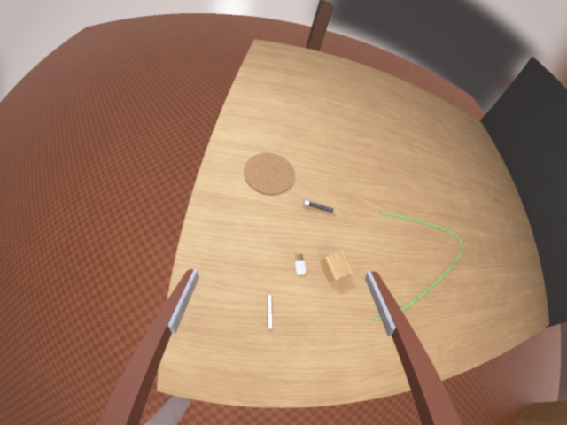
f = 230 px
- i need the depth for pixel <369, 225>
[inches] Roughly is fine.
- 17 inches
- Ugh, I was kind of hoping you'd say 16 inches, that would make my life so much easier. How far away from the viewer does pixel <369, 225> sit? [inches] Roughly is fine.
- 17 inches
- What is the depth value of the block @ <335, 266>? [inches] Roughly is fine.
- 14 inches
